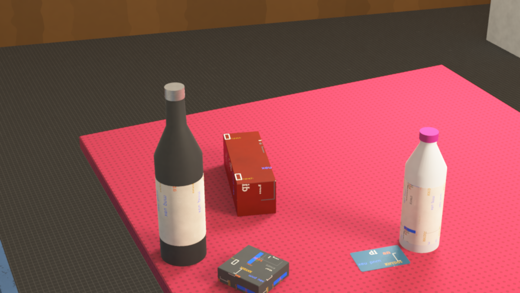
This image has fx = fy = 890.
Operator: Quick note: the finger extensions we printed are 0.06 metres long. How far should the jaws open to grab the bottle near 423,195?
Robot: I'd put it at 0.06 metres.
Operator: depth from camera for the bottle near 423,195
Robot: About 1.41 metres.
